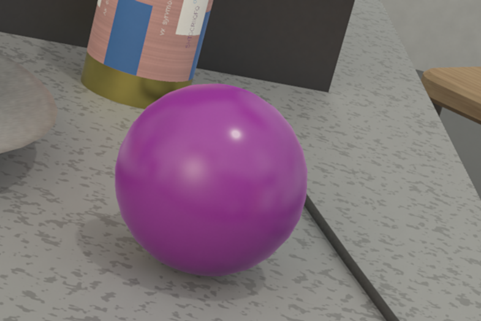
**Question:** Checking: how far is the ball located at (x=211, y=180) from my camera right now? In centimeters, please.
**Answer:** Approximately 46.4cm

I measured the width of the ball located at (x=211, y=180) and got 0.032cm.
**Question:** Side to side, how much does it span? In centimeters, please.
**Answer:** It looks closer to 6.4cm, so I'd double-check that 0.032cm.

